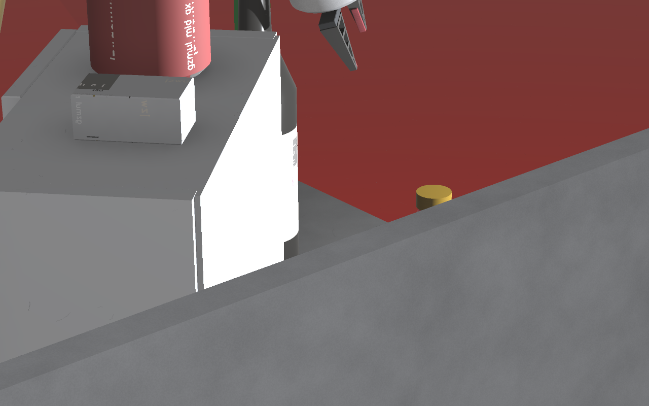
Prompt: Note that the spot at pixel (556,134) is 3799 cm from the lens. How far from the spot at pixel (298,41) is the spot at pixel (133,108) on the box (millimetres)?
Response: Somewhere around 3307 mm.

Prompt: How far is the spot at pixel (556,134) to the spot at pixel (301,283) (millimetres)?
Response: About 3050 mm.

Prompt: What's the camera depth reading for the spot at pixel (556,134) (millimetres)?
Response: It looks closer to 3799 mm, so I'd double-check that 3799 cm.

